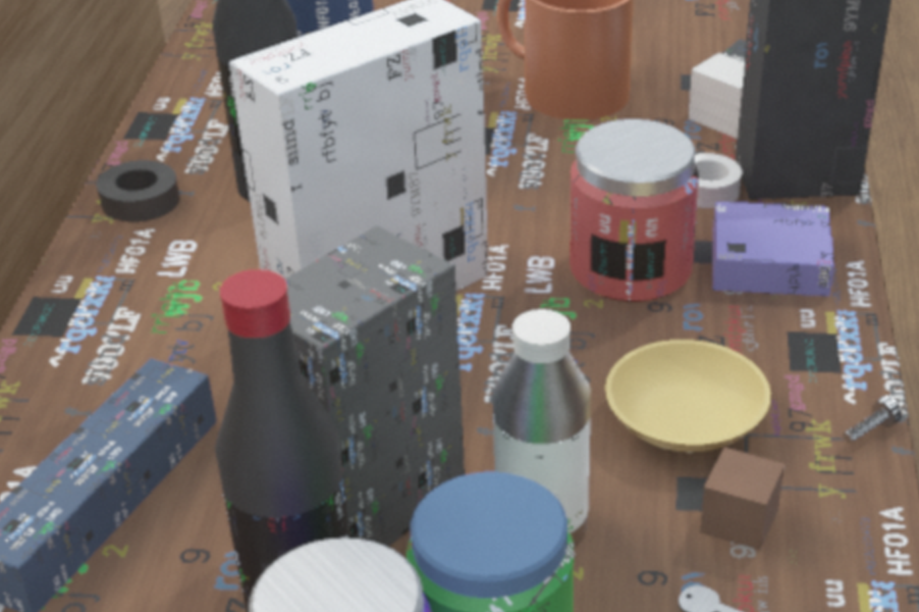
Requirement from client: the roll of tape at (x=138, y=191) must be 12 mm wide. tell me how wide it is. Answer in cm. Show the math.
Distance from the camera ≈ 113.8 cm
Opposite edges: (99, 191), (177, 191)
Apparent size = 177 - 99 = 78 px
Focal length ≈ 1510 px
Actual size = distance from the camera × apparent size / focal length = 113.8 × 78 / 1510 = 5.9 cm
